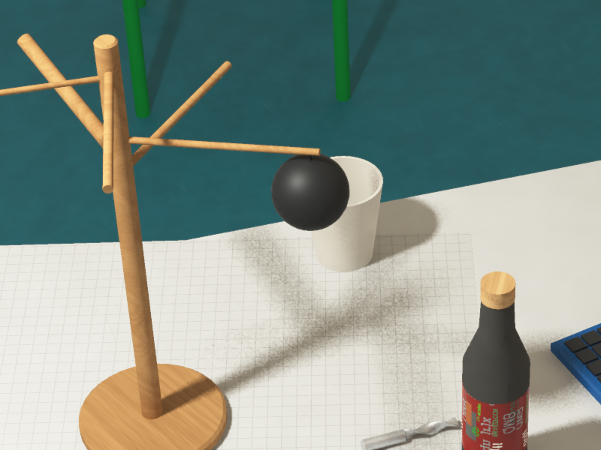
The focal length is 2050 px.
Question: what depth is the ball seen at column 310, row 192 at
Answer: 5.6 ft

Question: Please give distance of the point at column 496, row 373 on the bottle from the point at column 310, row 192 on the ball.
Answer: 0.8 ft

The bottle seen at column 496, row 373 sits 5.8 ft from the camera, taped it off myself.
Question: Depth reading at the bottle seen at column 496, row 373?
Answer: 5.8 ft

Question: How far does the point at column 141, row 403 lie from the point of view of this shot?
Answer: 6.3 ft

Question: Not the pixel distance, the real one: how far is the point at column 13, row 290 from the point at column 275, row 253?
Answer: 0.9 ft

